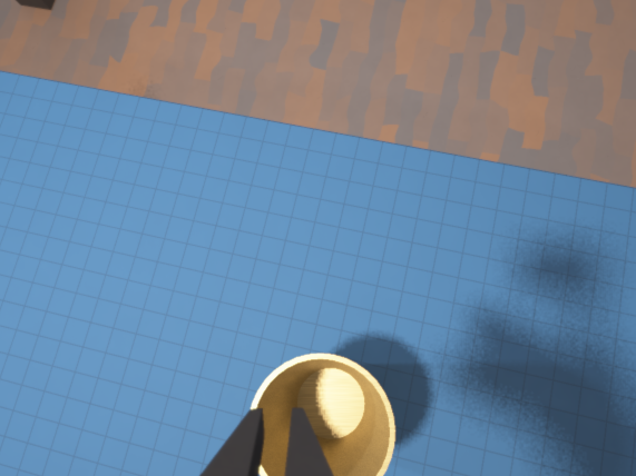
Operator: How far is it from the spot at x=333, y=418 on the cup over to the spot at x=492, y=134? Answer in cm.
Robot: 112.6
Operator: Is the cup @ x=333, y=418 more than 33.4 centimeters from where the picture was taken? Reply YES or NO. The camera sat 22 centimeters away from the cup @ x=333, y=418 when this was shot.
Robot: NO
